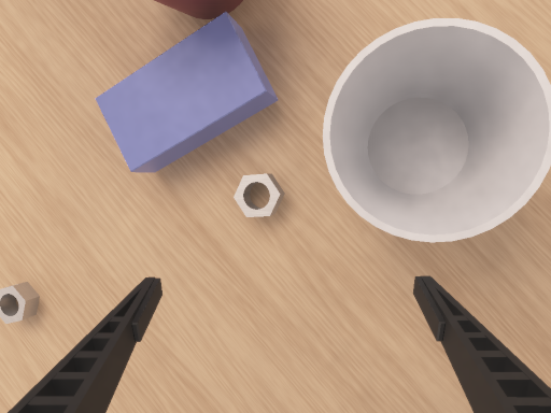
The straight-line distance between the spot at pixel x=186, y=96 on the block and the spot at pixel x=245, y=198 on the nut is 70 mm.
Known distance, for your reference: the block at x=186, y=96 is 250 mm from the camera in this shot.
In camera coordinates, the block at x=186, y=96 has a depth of 250 mm.
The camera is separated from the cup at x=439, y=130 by 243 mm.
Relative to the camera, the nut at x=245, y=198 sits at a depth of 267 mm.
